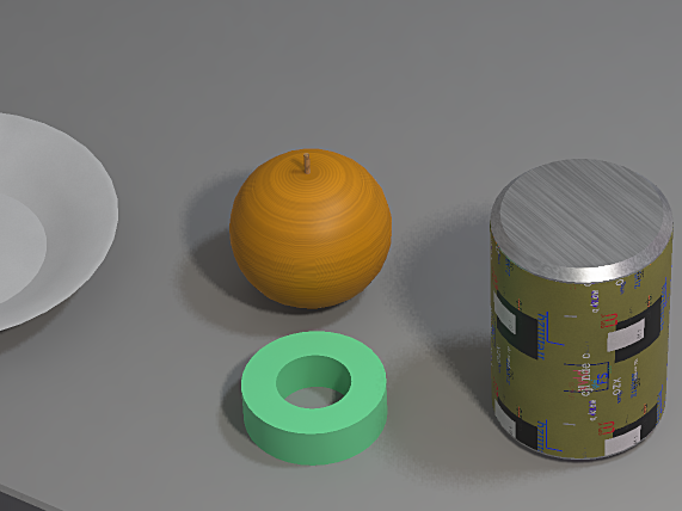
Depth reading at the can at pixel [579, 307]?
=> 1.36 meters
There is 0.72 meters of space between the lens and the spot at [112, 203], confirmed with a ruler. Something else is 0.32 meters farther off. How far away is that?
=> 1.04 meters
